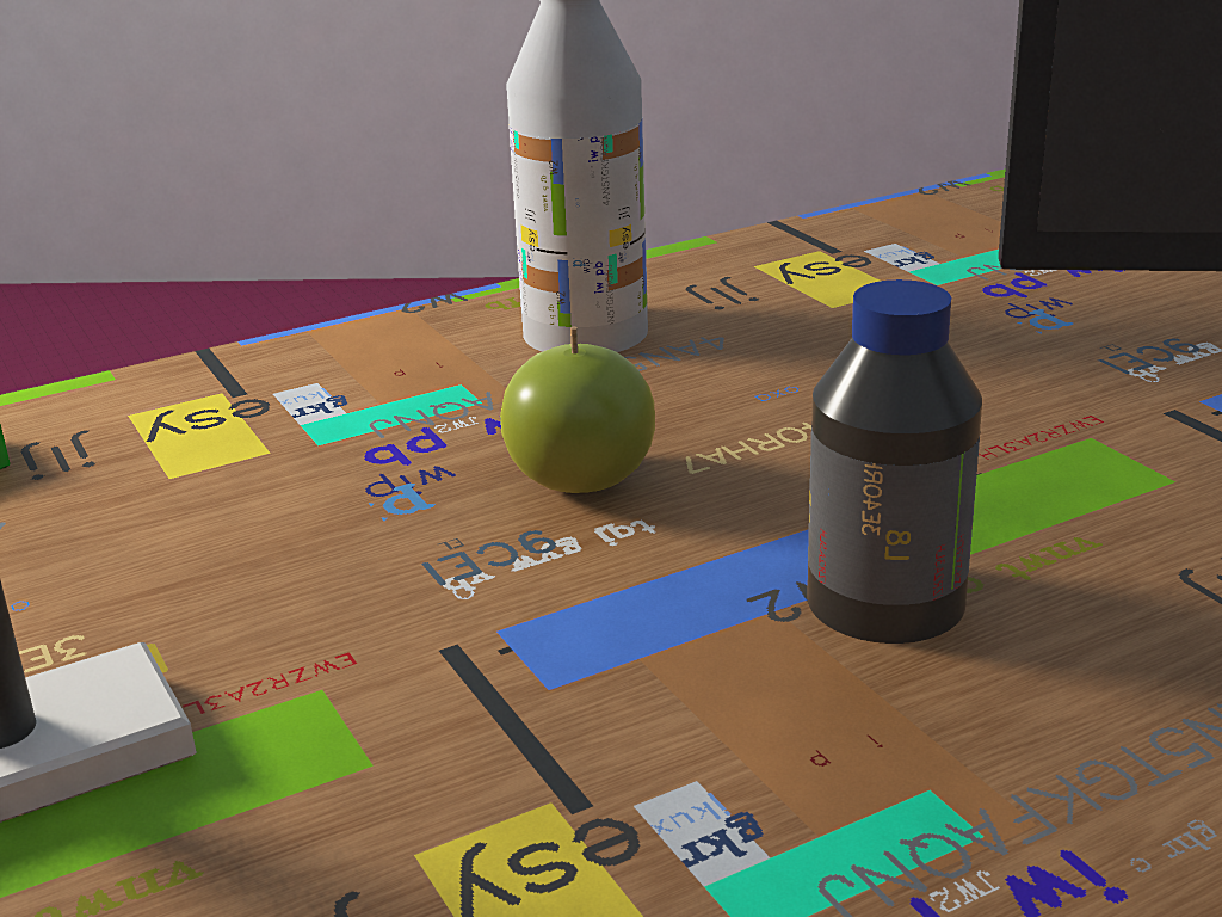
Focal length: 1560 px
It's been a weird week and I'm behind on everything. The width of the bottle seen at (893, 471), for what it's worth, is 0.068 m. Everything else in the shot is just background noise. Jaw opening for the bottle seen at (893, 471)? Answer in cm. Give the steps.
Actual size = 6.8 cm, as given
No estimate is needed, so the answer is 6.8 cm.
